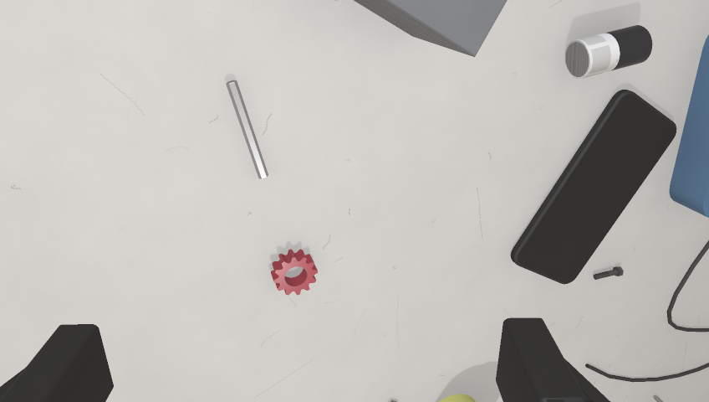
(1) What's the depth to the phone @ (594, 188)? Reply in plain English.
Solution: The phone @ (594, 188) sits about 41.4 cm away.
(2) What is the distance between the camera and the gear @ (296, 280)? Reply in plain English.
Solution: 36.5 cm.
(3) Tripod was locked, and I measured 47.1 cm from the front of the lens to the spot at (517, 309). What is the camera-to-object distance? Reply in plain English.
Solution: 47.1 cm.
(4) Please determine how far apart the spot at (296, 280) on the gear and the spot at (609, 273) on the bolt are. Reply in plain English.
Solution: It comes to 29.6 cm.
